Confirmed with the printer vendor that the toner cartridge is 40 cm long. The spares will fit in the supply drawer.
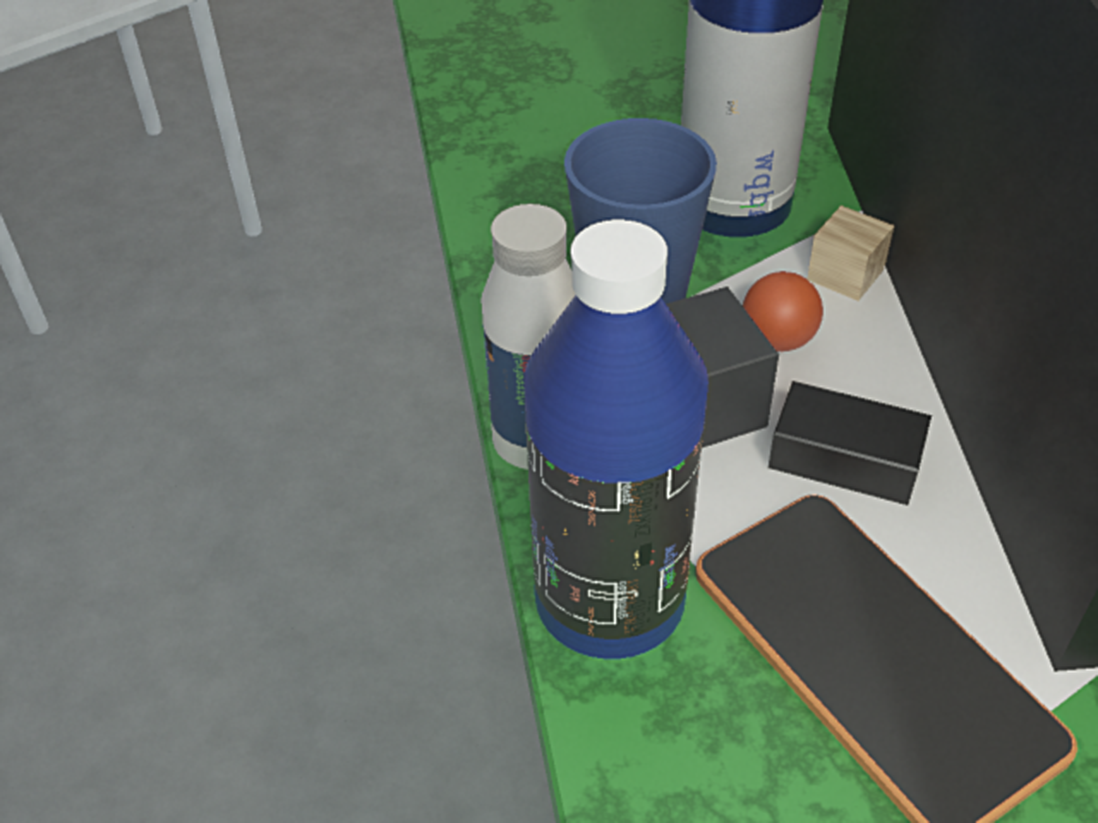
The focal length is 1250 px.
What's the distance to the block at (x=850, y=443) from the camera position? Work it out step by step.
Actual span ≈ 6.3 cm
Opposite edges: (777, 424), (921, 460)
Span in pixels = √((921 - 777)² + (460 - 424)²) = 148 px
Depth = focal length · actual span / span in pixels = 1250 · 6.3 / 148 = 53.2 cm
